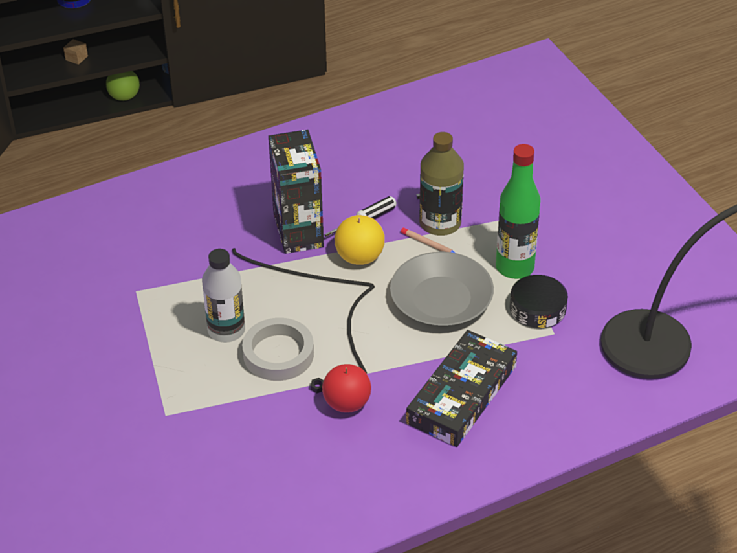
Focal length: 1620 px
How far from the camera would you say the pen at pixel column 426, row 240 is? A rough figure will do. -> 8 ft
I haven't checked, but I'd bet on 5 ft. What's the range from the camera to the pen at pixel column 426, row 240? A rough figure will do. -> 8 ft
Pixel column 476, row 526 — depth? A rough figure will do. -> 11 ft
